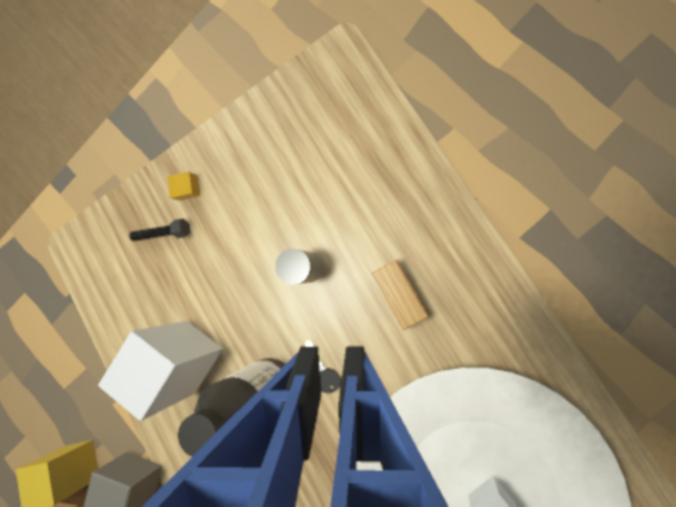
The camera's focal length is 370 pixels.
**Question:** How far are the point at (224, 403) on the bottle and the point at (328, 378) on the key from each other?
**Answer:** around 11cm

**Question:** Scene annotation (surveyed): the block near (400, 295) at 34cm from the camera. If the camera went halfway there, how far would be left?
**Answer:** 17cm

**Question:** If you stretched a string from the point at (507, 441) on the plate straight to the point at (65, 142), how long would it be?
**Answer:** around 171cm

